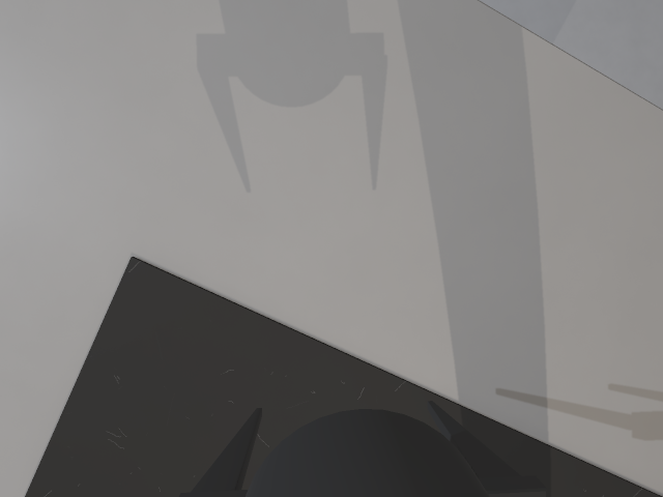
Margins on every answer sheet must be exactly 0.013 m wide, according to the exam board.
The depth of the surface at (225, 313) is 0.248 m.
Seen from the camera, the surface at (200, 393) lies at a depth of 0.252 m.
